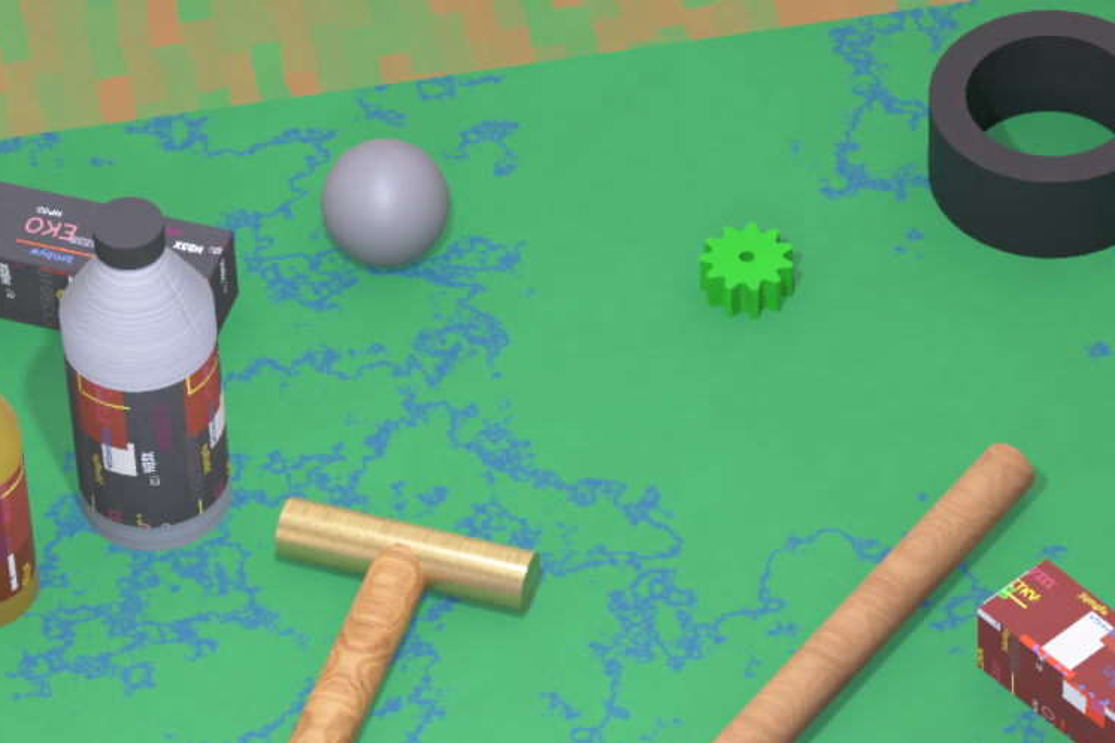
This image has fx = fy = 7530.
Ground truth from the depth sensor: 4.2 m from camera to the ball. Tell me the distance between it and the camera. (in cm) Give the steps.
Distance = 420.0 cm (as stated)
Answer: 420.0 cm
